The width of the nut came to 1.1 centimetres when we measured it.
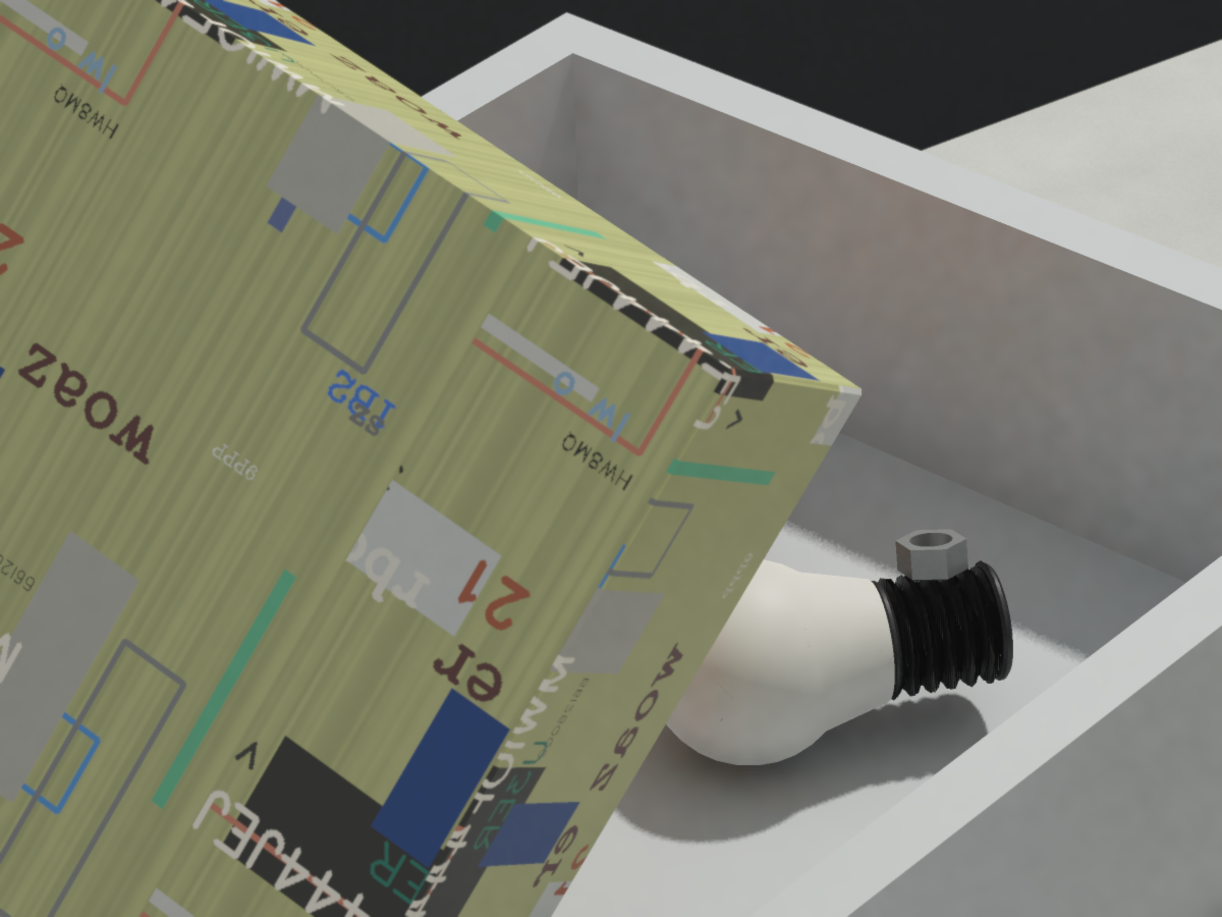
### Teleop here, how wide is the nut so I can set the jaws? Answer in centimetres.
1.1 centimetres

